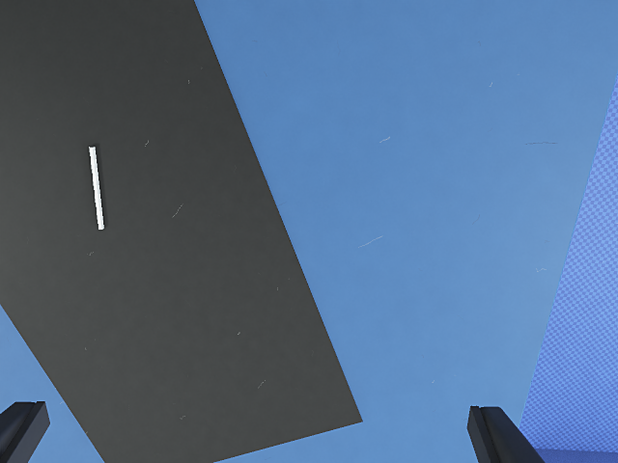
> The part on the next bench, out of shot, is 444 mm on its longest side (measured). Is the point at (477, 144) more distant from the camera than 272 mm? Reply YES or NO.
YES
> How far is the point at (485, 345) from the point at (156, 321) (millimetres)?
262 mm
